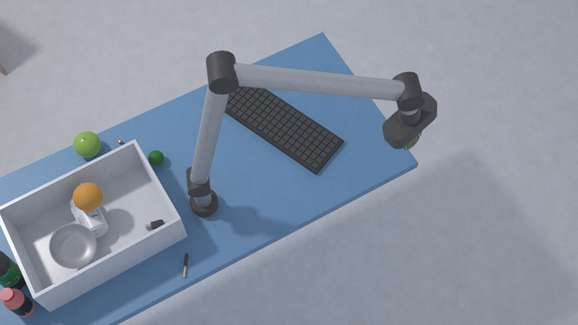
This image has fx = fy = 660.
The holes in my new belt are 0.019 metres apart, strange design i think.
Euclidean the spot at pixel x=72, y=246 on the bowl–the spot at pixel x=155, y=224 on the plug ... 0.21 metres
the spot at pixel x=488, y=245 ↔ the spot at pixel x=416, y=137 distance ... 1.11 metres
